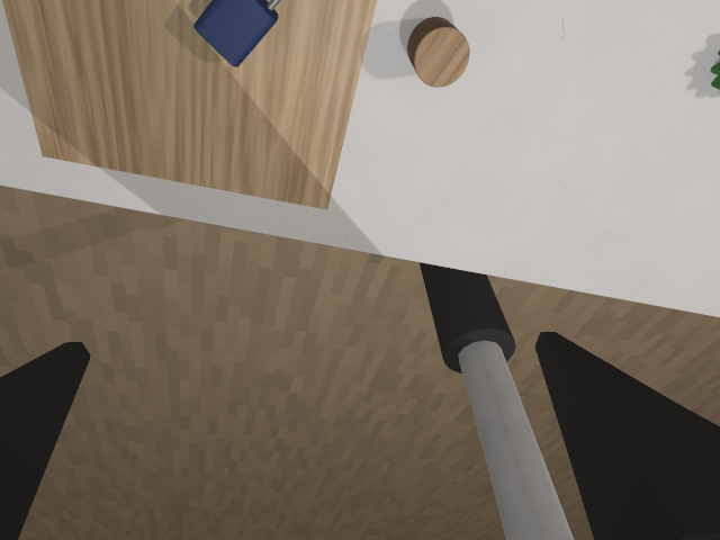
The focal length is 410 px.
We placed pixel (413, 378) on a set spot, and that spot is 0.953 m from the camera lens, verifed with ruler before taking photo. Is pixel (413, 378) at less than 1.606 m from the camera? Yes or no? Yes
